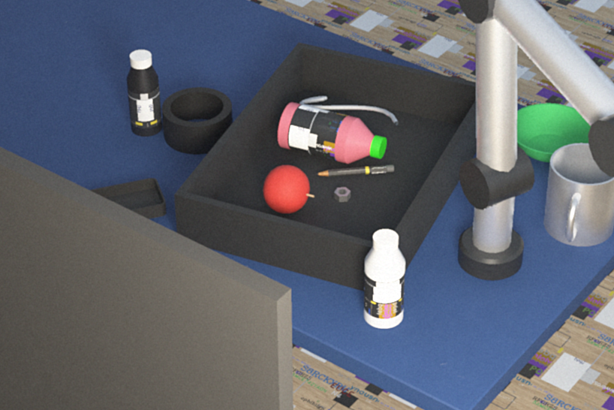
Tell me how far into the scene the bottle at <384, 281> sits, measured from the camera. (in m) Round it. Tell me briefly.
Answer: Depth: 1.9 metres.
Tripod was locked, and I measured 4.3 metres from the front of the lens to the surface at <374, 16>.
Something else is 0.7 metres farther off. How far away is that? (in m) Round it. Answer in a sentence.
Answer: Going by the figure you gave, it's 5 metres.
